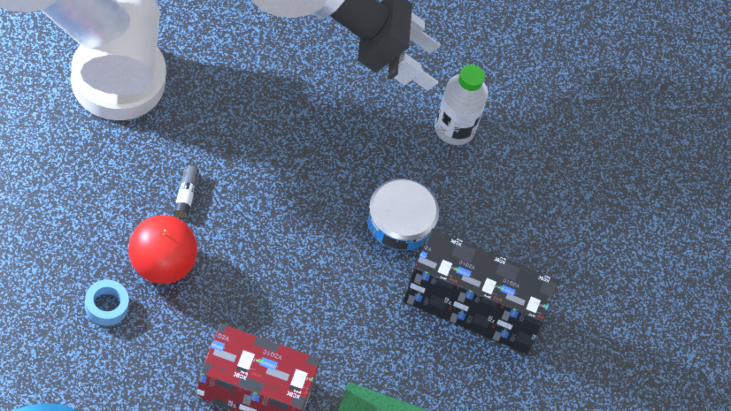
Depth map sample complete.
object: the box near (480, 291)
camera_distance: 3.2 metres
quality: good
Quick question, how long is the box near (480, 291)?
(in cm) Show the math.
Distance from the camera ≈ 320.0 cm (your figure)
Endpoints: (416, 264), (544, 318)
Apparent size = √((544 − 416)² + (318 − 264)²) = 139 px
Focal length ≈ 2010 px
Physical size = distance from the camera × apparent size ÷ focal length = 320.0 × 139 ÷ 2010 = 22.1 cm
